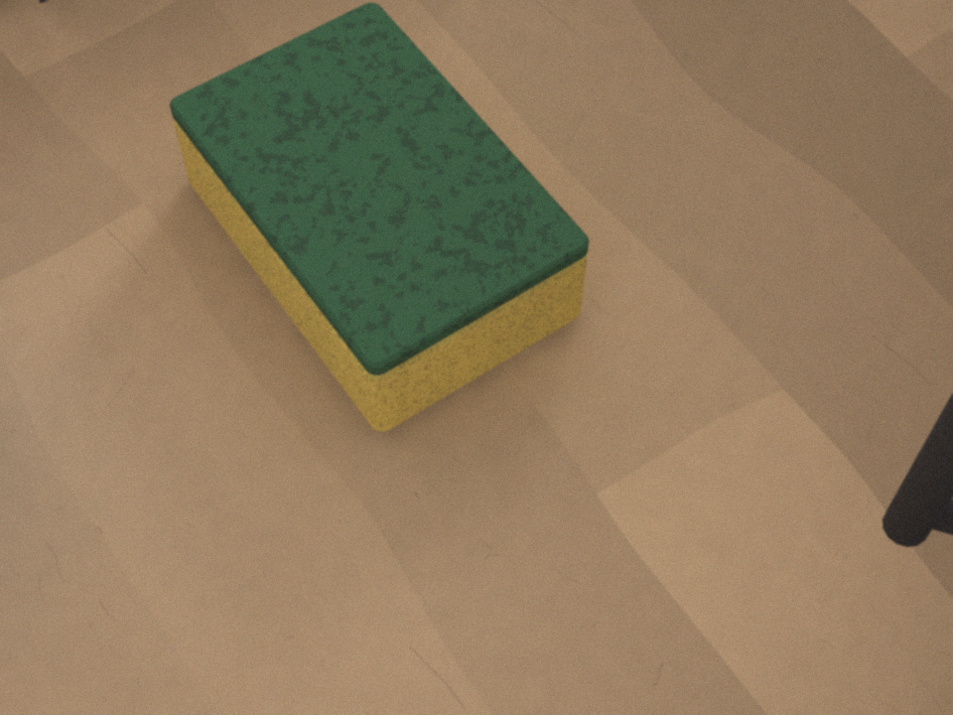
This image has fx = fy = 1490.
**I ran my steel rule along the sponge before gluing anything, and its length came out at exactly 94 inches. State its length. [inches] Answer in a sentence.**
It looks closer to 4.6 inches, so I'd double-check that 94 inches.

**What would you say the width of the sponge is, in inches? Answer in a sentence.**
That'd be about 3.1 inches.

